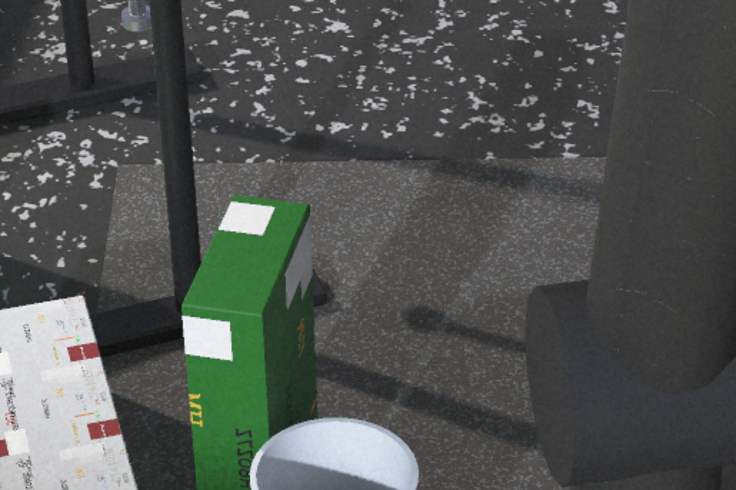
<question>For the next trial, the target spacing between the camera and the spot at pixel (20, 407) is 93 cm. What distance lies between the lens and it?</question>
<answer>118 cm</answer>
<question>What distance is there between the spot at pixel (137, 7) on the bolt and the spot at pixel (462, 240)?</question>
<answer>25.3 cm</answer>
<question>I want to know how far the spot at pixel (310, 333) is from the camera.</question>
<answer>116.8 cm</answer>
